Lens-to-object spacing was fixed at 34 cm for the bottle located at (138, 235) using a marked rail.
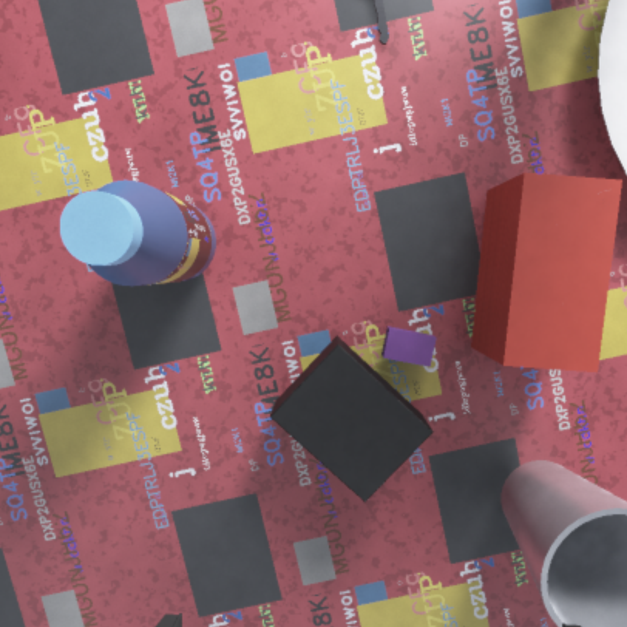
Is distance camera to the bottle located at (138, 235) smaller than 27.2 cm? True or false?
false

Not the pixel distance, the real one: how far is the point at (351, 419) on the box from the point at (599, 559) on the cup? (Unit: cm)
21.9 cm

